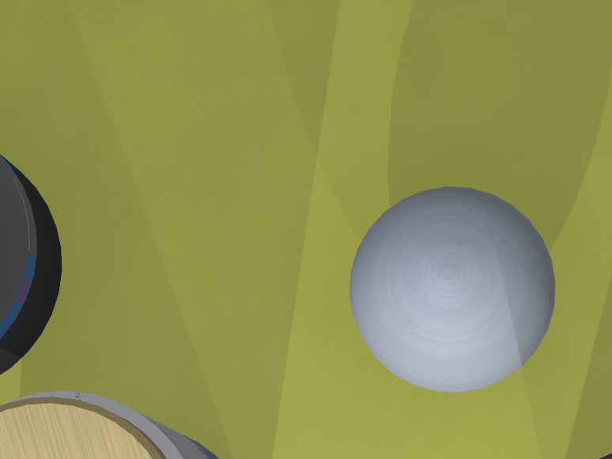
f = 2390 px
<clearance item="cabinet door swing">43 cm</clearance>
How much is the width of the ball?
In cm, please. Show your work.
Depth ≈ 76.2 cm
Edges: (369, 347), (536, 230)
Span in the image = √((536 − 369)² + (347 − 230)²) = 204 px
Actual span = depth × span in the image ÷ focal length = 76.2 × 204 ÷ 2390 = 6.5 cm
